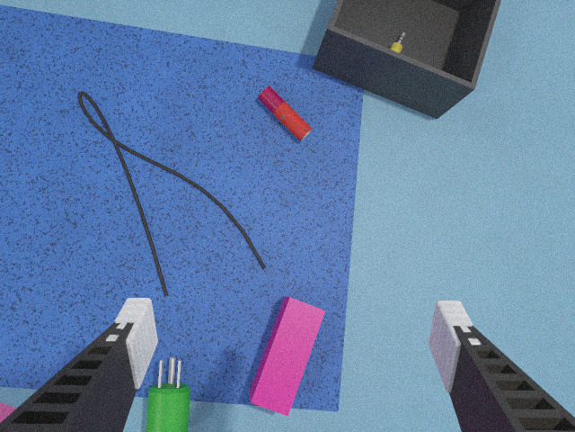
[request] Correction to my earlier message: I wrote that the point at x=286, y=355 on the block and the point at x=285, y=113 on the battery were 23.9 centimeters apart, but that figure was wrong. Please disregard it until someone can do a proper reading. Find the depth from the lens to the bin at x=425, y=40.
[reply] Depth: 40.4 centimeters.
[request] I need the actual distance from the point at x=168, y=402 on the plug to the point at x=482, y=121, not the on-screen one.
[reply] I get 34.4 centimeters.
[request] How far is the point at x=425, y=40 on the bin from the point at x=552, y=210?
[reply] About 18.8 centimeters apart.
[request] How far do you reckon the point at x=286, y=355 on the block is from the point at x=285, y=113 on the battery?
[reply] Roughly 18.6 centimeters in a straight line.
